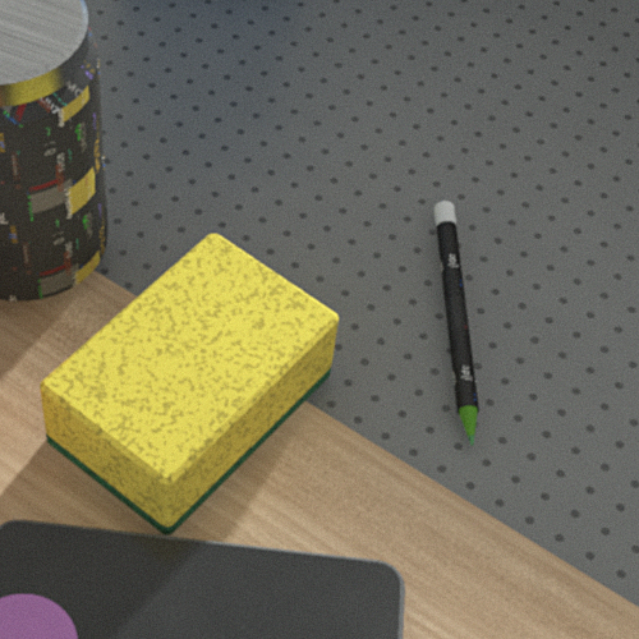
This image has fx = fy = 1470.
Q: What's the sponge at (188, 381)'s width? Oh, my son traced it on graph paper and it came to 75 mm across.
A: 75 mm.
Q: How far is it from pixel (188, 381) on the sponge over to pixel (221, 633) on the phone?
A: 95 mm.
